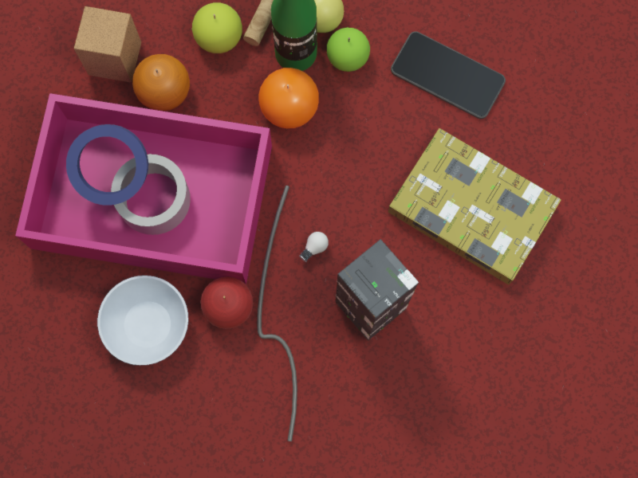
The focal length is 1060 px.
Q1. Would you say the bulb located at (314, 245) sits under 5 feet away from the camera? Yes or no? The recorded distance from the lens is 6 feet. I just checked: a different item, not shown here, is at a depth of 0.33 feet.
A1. no

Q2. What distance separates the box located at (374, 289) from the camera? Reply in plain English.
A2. 5 feet from the camera.

